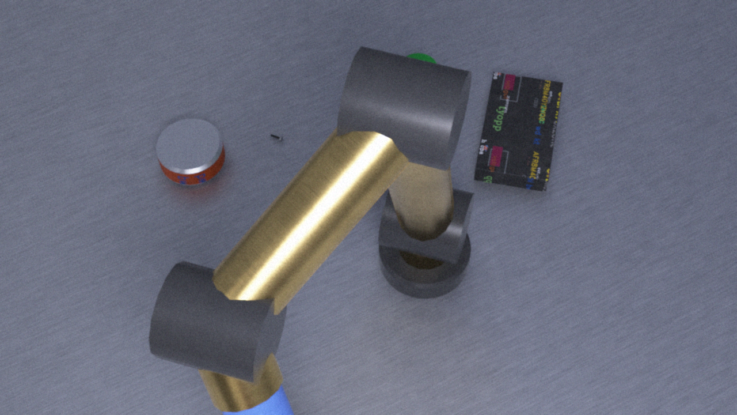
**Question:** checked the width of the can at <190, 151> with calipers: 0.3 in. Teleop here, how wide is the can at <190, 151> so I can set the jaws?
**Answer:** 0.3 in can't be right. It looks like about 0.3ft.

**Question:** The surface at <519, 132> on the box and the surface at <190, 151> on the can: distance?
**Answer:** 1.4ft

